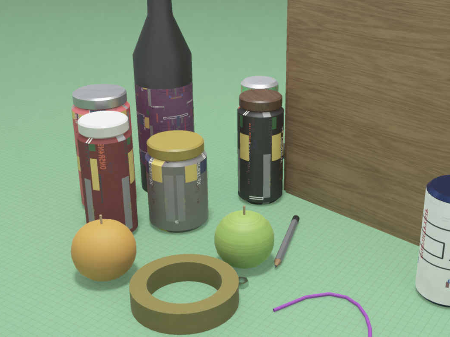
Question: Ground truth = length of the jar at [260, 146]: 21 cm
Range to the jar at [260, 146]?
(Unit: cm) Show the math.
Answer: Actual size = 21.0 cm (from the question)
Endpoints: (260, 88), (260, 204)
Size in pixels = 204 - 88 = 116 px
Focal length ≈ 690 px
Distance from the camera = focal length × actual size / size in pixels = 690 × 21.0 / 116 = 124.9 cm
